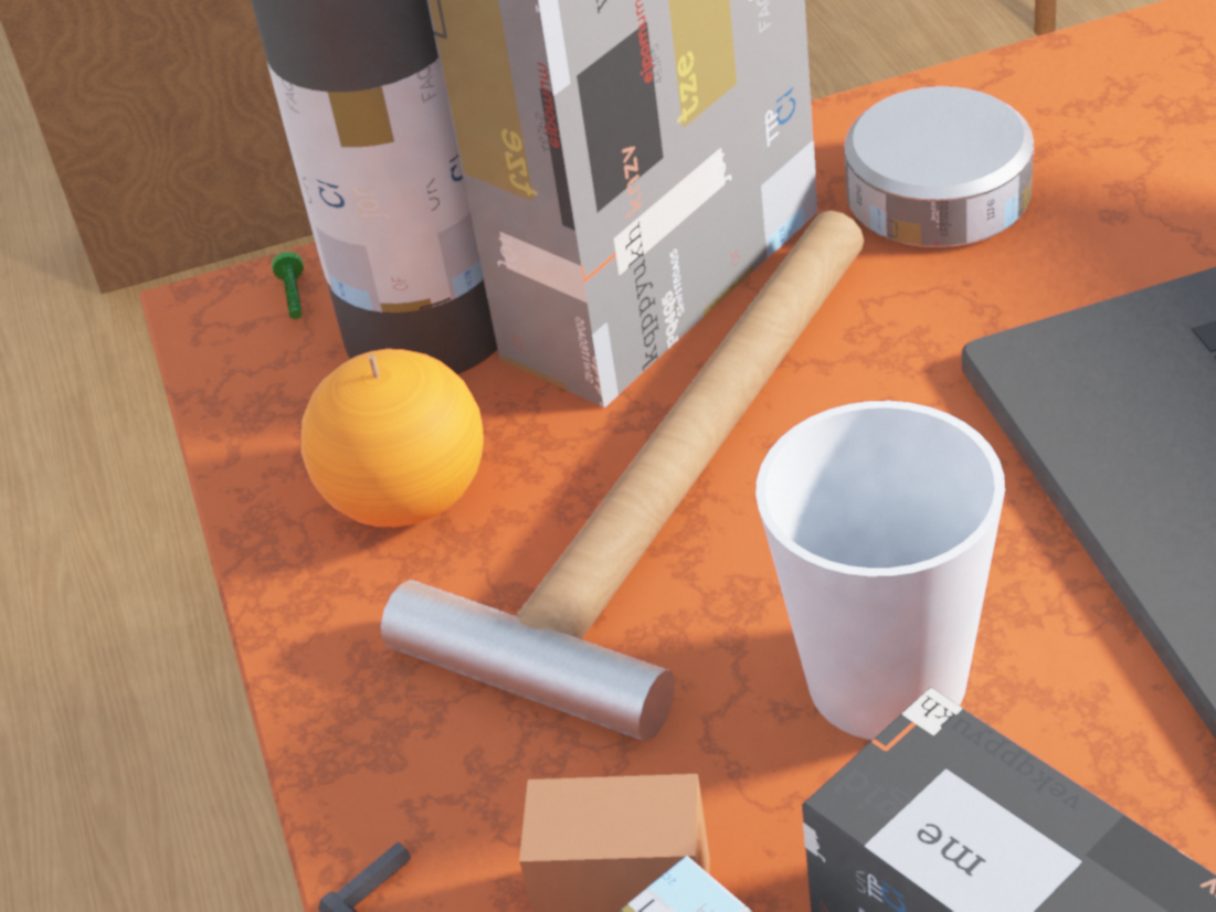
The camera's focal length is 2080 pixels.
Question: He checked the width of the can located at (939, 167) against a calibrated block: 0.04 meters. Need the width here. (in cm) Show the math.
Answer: True size ≈ 4.0 cm (from the question)
No estimate is needed, so the answer is 4.0 cm.
